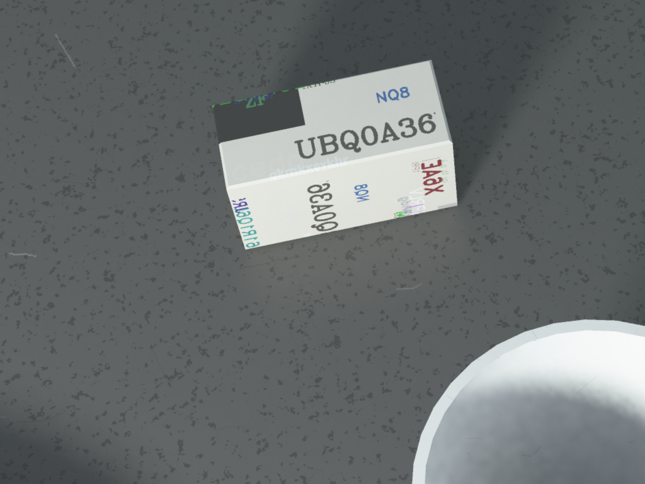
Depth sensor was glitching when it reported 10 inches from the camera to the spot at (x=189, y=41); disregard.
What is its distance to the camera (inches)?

22.8

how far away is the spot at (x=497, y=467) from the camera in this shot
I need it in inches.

17.6

